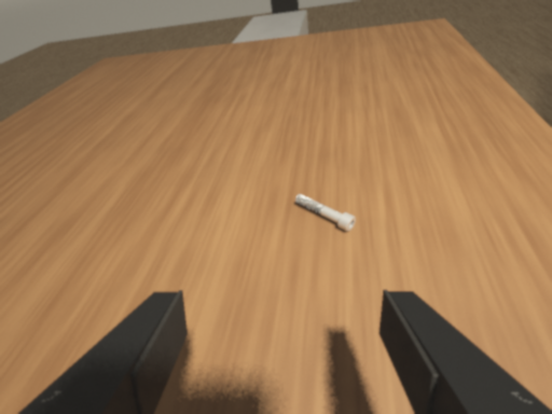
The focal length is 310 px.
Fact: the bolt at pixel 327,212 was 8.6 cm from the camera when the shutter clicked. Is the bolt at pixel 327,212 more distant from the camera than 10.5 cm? no
